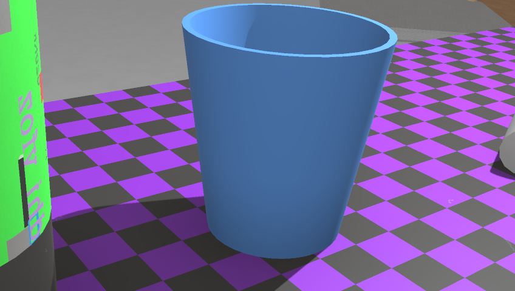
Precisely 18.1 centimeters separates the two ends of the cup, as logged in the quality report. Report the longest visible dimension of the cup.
18.1 centimeters.
